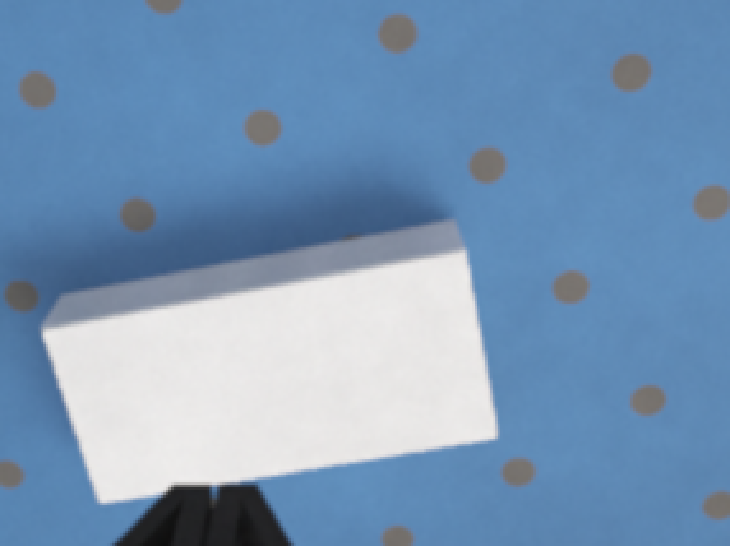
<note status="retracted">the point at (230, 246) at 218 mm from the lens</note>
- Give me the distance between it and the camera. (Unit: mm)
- 271 mm.
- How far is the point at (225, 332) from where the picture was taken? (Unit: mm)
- 256 mm.
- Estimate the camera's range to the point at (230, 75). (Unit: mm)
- 253 mm.
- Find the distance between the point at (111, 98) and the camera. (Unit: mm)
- 254 mm.
